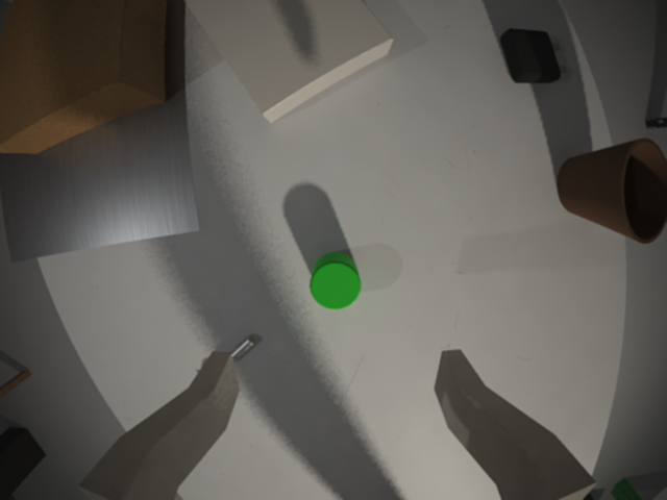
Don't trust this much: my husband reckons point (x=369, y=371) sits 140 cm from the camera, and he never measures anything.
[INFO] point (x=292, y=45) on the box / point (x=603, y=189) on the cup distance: 23.7 cm.
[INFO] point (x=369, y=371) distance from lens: 26.2 cm.
